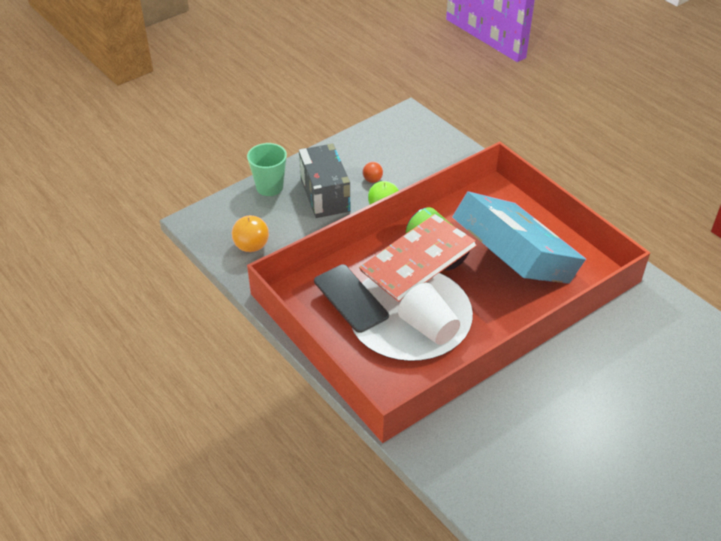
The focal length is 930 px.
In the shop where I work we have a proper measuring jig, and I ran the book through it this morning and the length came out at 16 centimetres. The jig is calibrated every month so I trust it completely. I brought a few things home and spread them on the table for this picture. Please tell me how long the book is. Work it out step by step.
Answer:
True size ~ 16.0 cm, as given
So the length is 16.0 cm.
